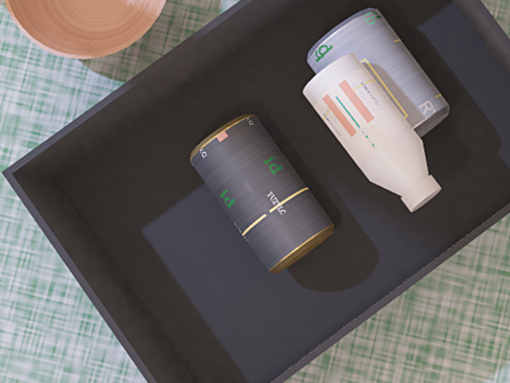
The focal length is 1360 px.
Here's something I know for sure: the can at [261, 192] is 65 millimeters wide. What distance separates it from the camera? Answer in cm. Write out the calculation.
Real span ~ 6.5 cm, as given
Endpoints: (229, 215), (293, 169)
Span in the image = sqrt((293 - 229)**2 + (215 - 169)**2) = 79 px
Depth = focal length * real span / span in the image = 1360 * 6.5 / 79 = 111.9 cm
